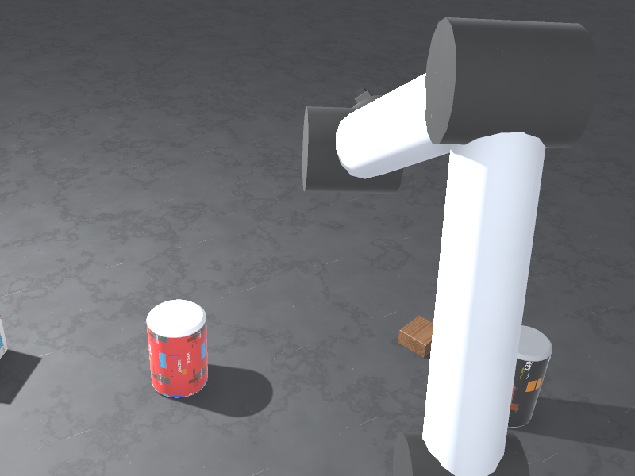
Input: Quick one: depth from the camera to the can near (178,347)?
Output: 87 cm.
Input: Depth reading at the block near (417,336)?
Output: 101.6 cm.
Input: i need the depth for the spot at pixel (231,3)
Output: 258.5 cm.
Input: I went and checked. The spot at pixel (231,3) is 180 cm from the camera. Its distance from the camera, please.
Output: 180 cm.
